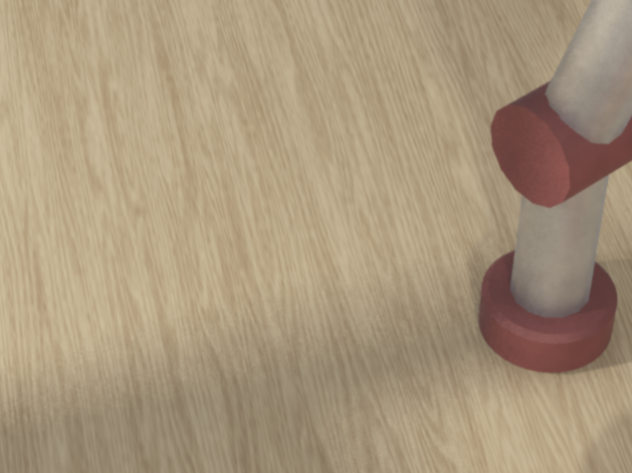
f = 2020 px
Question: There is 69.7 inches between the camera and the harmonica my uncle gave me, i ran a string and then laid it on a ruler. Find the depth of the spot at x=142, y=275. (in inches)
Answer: 51.6 inches.

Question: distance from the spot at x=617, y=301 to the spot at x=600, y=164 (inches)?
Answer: 5.7 inches.

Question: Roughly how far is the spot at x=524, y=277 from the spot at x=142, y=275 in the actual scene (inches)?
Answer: 9.9 inches.

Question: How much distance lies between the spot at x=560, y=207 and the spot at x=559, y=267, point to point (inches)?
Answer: 2 inches.

